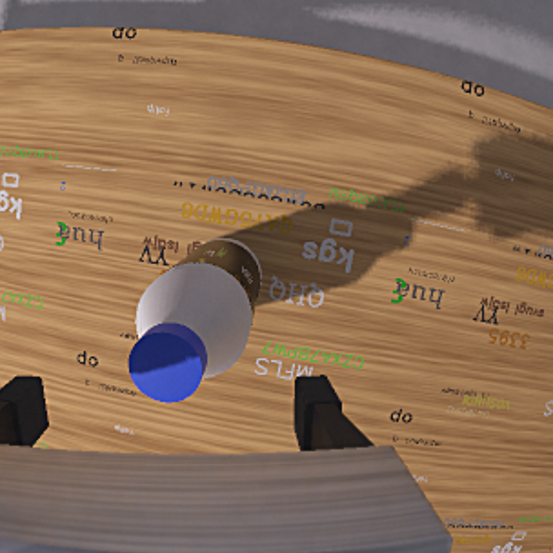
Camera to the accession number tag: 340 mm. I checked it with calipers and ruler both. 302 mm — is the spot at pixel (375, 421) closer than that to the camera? nope
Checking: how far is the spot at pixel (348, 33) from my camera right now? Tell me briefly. 968 mm, roughly.
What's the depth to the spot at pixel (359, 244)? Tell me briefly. About 350 mm from the camera.
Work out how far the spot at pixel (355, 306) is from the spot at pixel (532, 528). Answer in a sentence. It's about 334 mm.
